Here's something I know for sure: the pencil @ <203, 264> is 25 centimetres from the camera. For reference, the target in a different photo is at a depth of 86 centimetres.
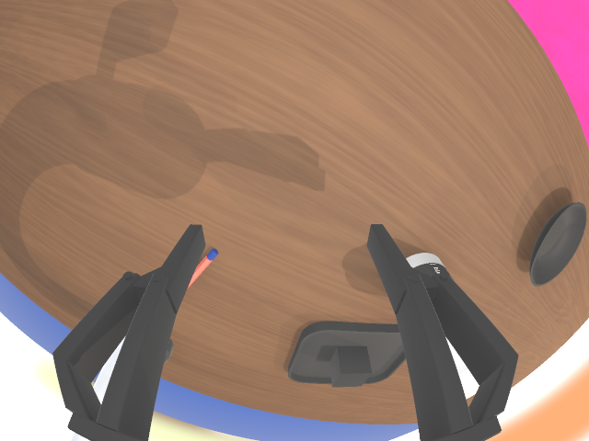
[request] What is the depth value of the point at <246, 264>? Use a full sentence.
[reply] The point at <246, 264> sits 25.9 centimetres from the camera.
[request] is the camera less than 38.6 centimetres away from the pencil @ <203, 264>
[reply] Yes
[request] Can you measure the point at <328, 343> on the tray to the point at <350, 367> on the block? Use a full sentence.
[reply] Taking depth into account, the point at <328, 343> on the tray and the point at <350, 367> on the block are 4.7 centimetres apart.
